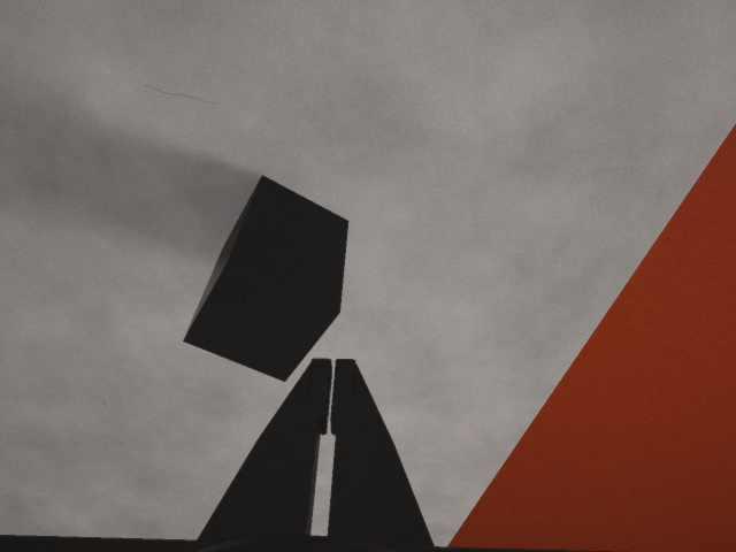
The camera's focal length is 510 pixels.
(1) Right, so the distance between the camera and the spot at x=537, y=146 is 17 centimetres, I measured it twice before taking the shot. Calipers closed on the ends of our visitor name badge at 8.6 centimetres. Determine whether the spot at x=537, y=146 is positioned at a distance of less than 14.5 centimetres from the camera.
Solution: no
